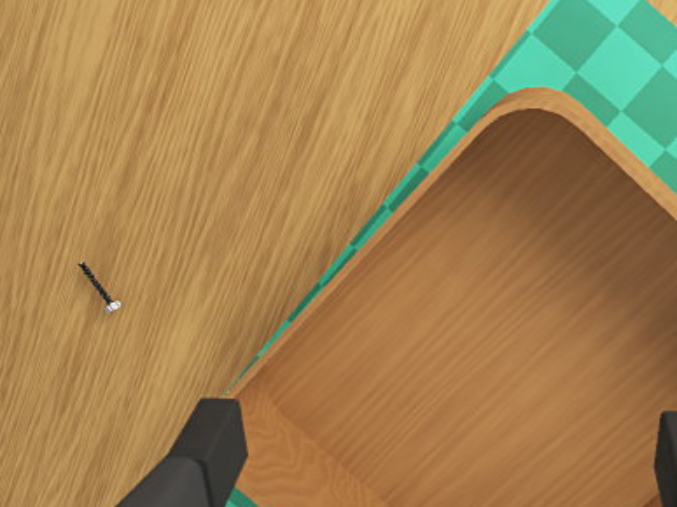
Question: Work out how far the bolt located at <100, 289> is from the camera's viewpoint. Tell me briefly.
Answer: The z-distance from the camera to the bolt located at <100, 289> is 352 millimeters.

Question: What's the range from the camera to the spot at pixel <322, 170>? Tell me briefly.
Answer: The camera is separated from the spot at pixel <322, 170> by 310 millimeters.

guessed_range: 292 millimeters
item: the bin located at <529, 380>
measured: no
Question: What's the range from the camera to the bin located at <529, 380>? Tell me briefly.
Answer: The bin located at <529, 380> sits 307 millimeters from the camera.

